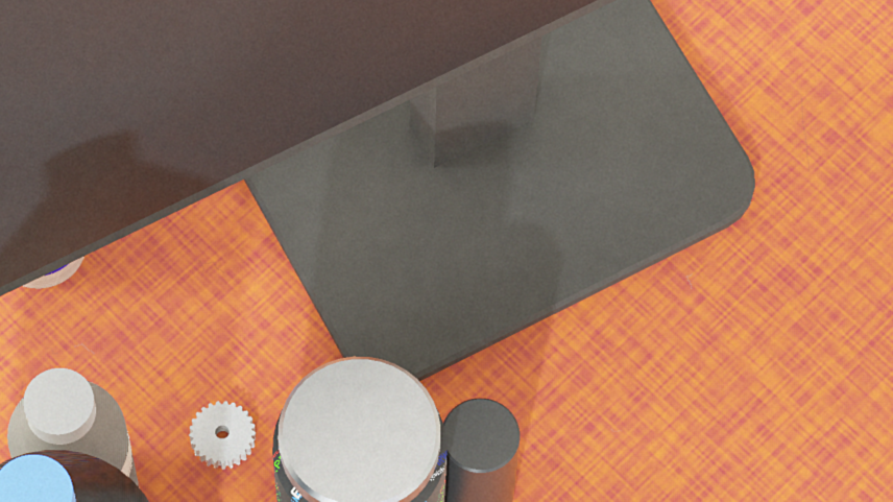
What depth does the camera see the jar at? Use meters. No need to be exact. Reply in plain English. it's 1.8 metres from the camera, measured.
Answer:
It's 1.8 metres away.
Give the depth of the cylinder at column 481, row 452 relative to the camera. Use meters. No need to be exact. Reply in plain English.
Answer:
Depth: 1.9 metres.
